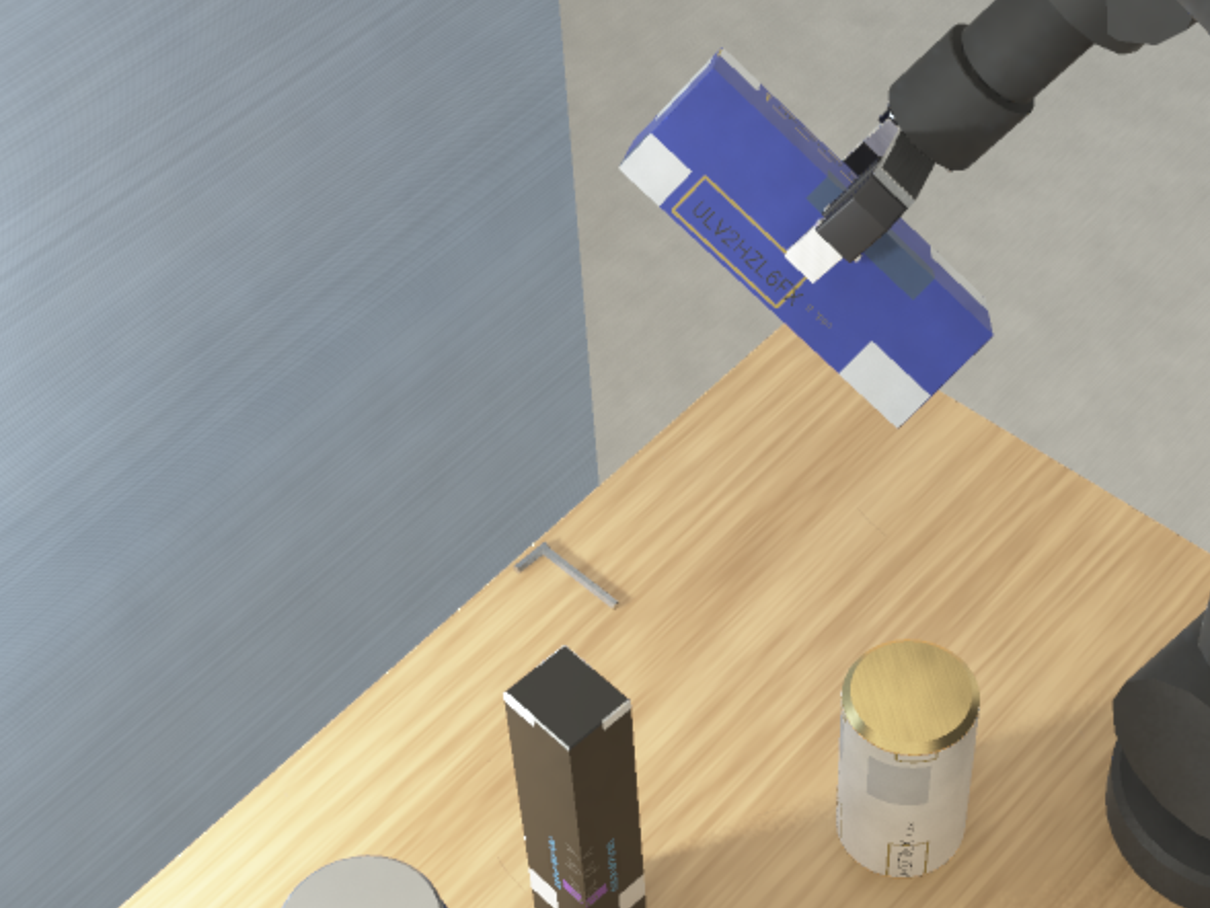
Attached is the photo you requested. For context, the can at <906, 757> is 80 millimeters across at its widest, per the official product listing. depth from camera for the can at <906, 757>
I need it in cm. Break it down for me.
True size = 8.0 cm (as stated)
Edges: (840, 751), (970, 765)
Apparent size = √((970 - 840)² + (765 - 751)²) = 131 px
Focal length ≈ 2380 px
Depth = focal length × true size / apparent size = 2380 × 8.0 / 131 = 145.3 cm
